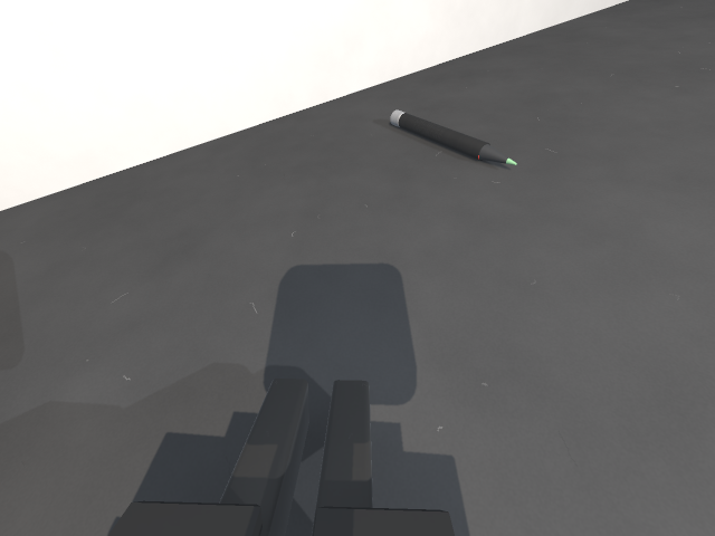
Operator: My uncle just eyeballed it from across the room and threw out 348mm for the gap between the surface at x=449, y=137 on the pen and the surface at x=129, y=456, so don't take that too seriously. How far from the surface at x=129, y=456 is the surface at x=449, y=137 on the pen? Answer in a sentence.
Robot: A string stretched from the surface at x=449, y=137 on the pen to the surface at x=129, y=456 would measure 202mm.
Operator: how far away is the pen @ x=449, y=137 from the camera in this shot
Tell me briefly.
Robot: The pen @ x=449, y=137 has a depth from the camera of 188mm.
